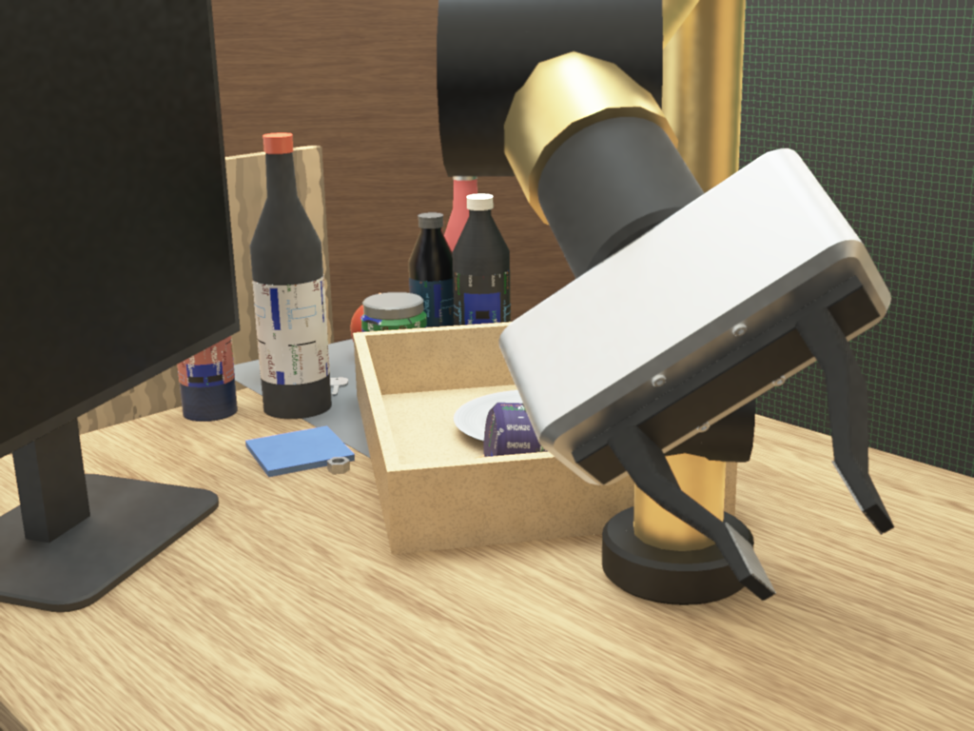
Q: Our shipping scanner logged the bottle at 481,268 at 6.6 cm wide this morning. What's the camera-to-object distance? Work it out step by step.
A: Physical size ~ 6.6 cm (given)
Opposite edges: (453, 260), (509, 259)
Size in the image = sqrt((509 - 453)**2 + (260 - 259)**2) = 56 px
Focal length ~ 1200 px
Depth = focal length * physical size / size in the image = 1200 * 6.6 / 56 = 141.4 cm
